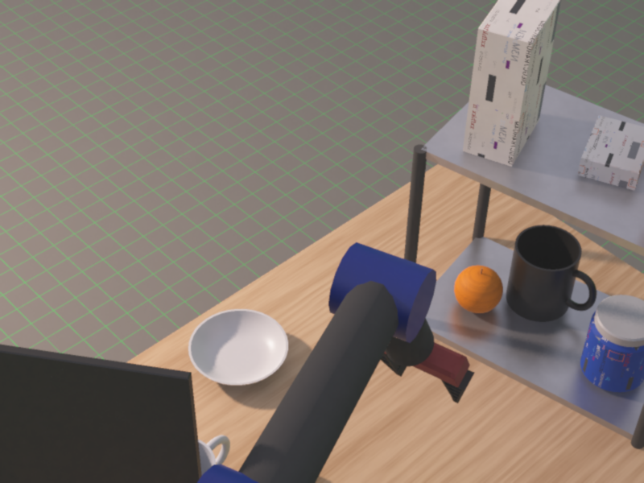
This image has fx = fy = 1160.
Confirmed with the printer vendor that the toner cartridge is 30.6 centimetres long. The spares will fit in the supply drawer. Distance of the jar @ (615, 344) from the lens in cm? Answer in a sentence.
The depth of the jar @ (615, 344) is 141.7 centimetres.

